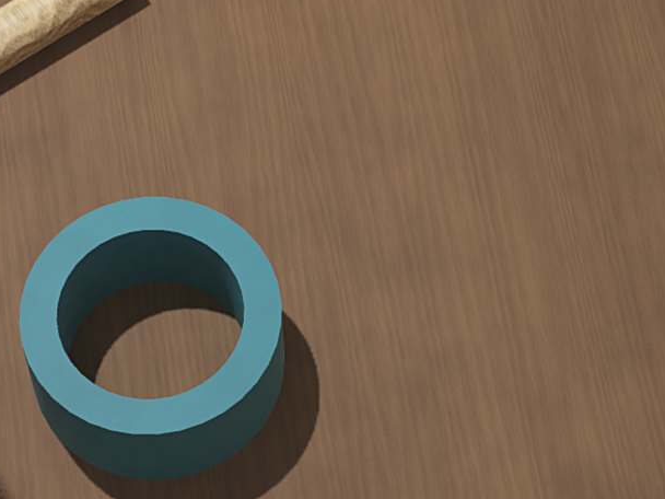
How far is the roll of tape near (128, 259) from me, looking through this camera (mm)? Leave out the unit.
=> 1147
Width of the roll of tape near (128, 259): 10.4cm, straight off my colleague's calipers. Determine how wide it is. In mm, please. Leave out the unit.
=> 104
